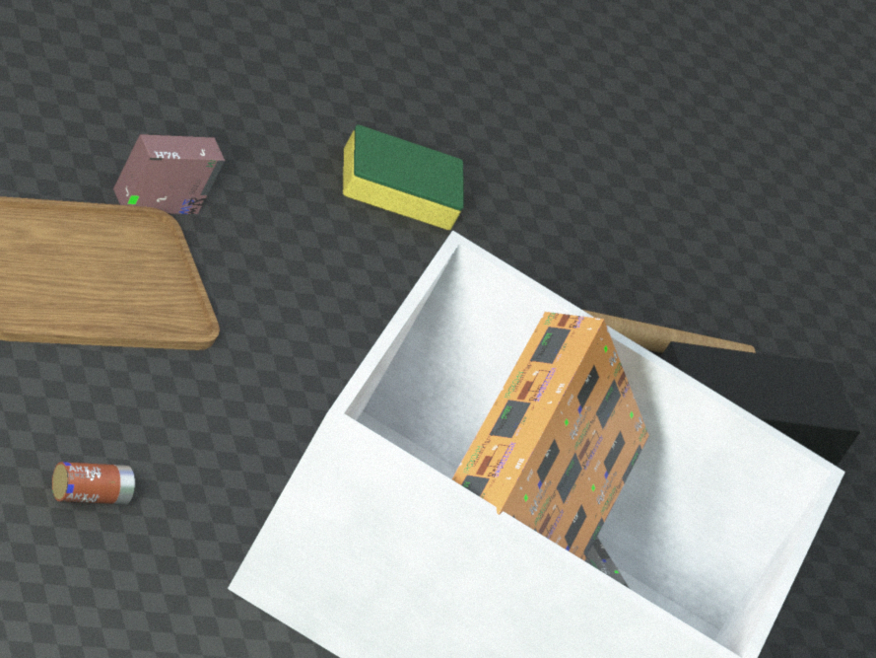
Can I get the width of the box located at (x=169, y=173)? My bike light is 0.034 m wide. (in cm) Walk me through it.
Distance from the camera ~ 343.8 cm
Opposite edges: (121, 172), (215, 176)
Apparent span = sqrt((215 - 121)**2 + (176 - 172)**2) = 94 px
Focal length ~ 3760 px
True span = distance from the camera * apparent span / focal length = 343.8 * 94 / 3760 = 8.6 cm
